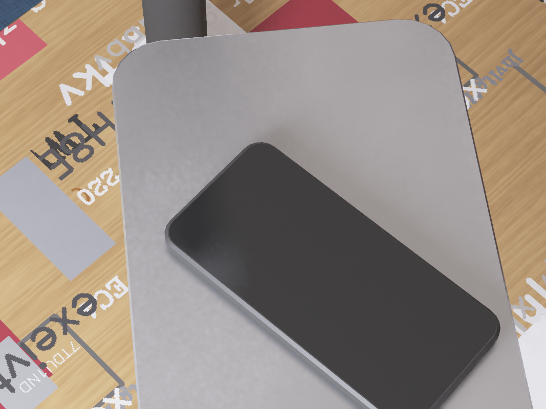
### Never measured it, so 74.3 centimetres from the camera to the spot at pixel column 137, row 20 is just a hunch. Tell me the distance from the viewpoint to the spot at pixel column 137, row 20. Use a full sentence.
The camera is separated from the spot at pixel column 137, row 20 by 101 centimetres.

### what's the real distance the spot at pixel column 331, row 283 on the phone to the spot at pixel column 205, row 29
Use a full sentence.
The distance from the spot at pixel column 331, row 283 on the phone to the spot at pixel column 205, row 29 is 32.6 centimetres.

